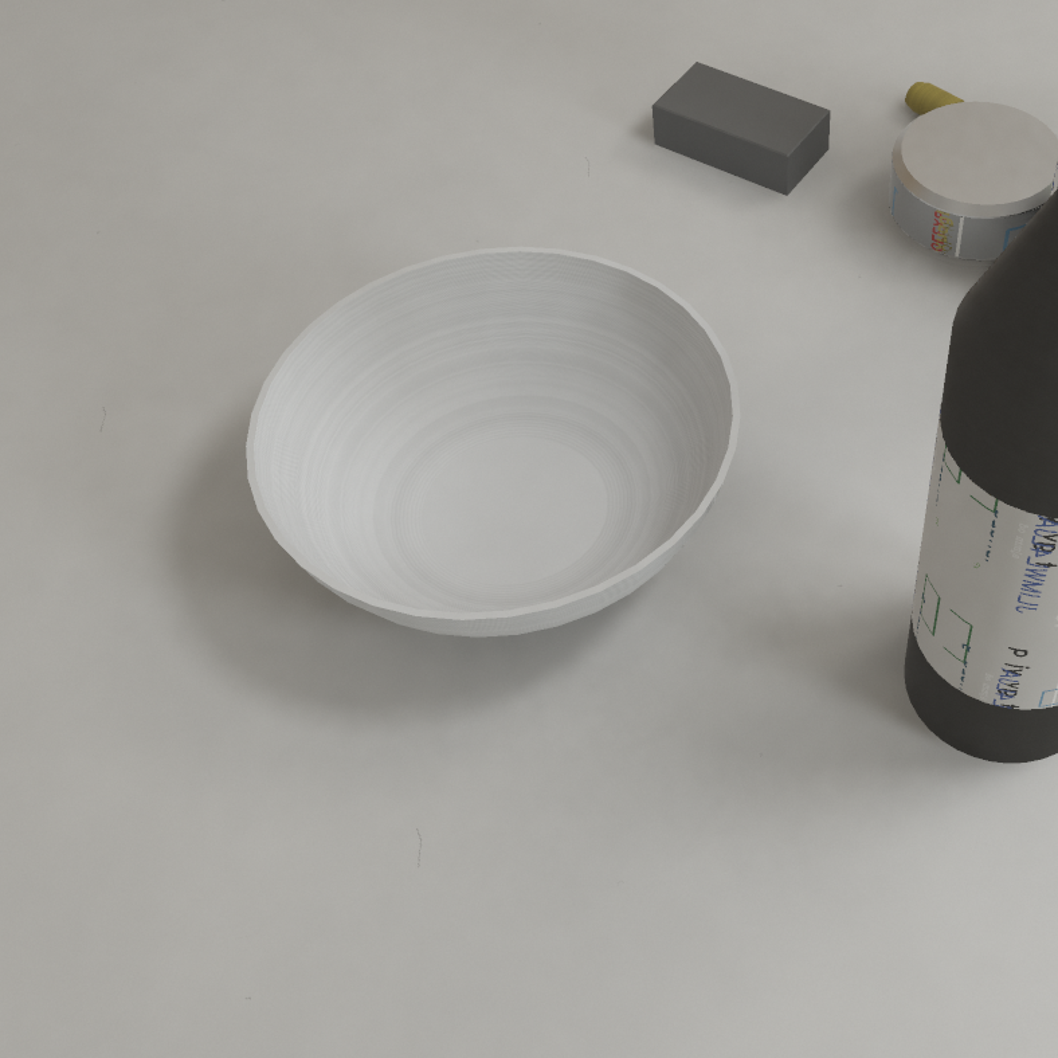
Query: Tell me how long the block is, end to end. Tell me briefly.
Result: Looks like 3.4 in.
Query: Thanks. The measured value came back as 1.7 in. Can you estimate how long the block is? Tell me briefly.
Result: According to the information above, 1.7 in.
